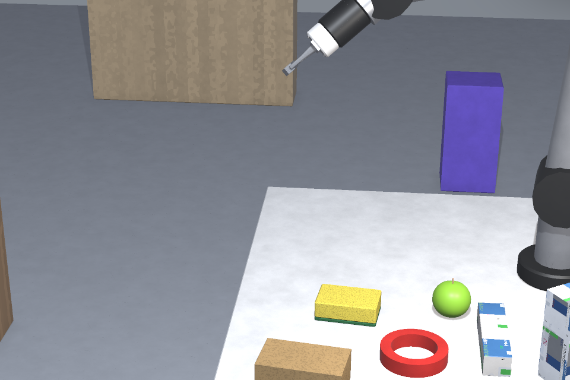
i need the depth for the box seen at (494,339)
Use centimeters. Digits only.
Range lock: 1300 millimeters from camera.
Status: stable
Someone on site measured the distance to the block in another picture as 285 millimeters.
130
